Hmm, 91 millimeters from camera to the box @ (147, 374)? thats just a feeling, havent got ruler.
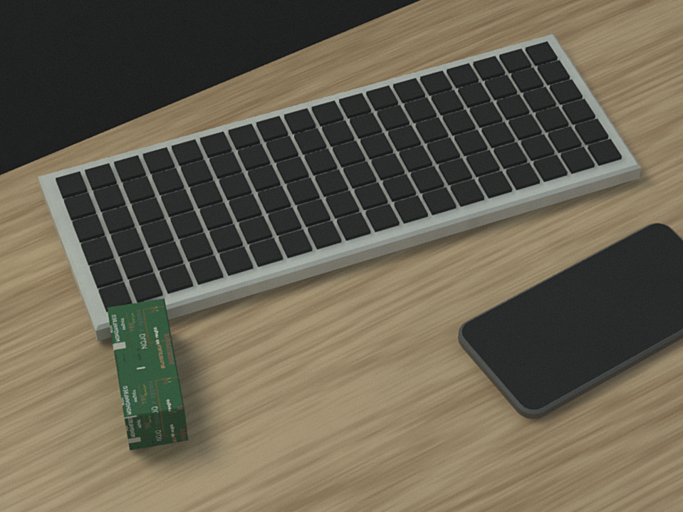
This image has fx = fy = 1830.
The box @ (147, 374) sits 1027 millimeters from the camera.
